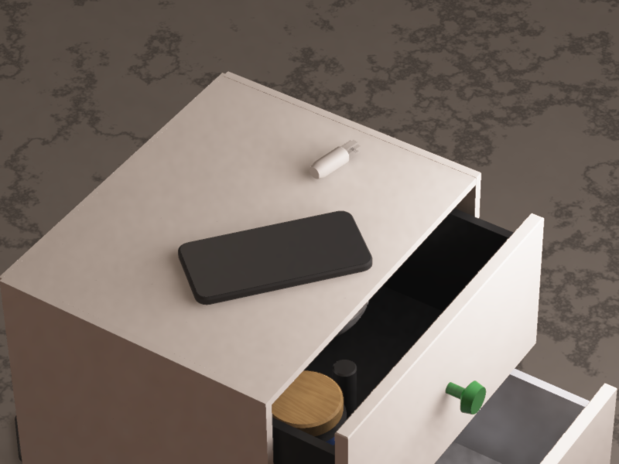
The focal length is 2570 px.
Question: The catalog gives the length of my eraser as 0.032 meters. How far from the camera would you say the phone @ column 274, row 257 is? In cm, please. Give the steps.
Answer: Real size ~ 14.7 cm
Edge pixels: (185, 276), (362, 238)
Size in the image = sqrt((362 - 185)**2 + (276 - 238)**2) = 181 px
Distance from the camera = focal length * real size / size in the image = 2570 * 14.7 / 181 = 208.7 cm
